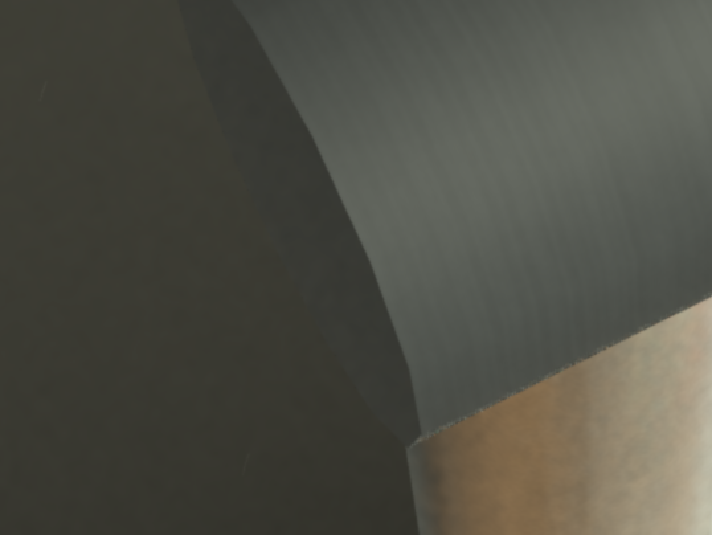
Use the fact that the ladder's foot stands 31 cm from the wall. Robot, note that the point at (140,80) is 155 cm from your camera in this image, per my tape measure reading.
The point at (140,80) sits 155 cm from the camera.
